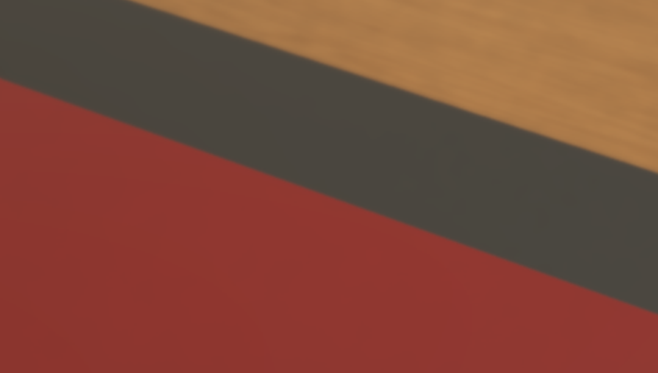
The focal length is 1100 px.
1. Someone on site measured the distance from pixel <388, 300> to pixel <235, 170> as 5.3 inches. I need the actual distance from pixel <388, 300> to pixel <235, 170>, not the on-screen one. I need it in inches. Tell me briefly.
Straight line: 5.3 inches.
